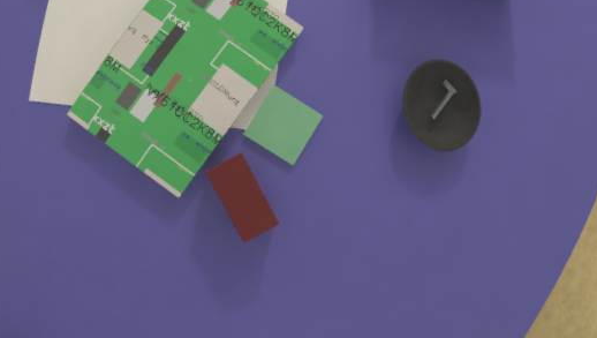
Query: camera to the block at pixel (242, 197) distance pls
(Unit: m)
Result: 0.387 meters
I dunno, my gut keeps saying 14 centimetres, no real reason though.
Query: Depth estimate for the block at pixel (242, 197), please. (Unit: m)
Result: 0.387 meters
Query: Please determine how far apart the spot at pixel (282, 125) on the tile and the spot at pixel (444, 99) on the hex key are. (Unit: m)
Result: 0.181 meters
